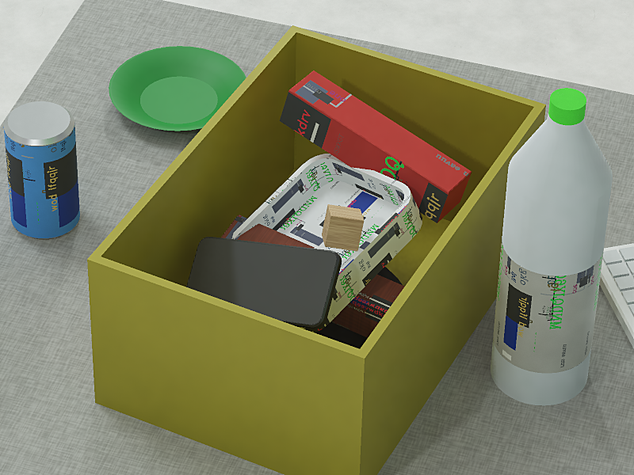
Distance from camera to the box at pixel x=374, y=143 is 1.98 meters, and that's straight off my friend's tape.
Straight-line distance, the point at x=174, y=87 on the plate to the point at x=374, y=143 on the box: 0.34 meters.
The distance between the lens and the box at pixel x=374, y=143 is 1.98 meters.
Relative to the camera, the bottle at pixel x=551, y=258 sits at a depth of 1.87 meters.
